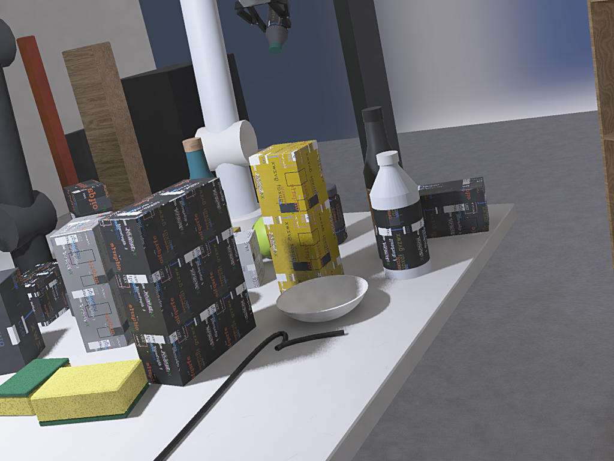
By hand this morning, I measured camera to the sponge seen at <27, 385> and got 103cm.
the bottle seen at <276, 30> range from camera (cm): 205.1
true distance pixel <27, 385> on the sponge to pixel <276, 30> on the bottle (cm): 131
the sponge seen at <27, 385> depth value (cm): 103
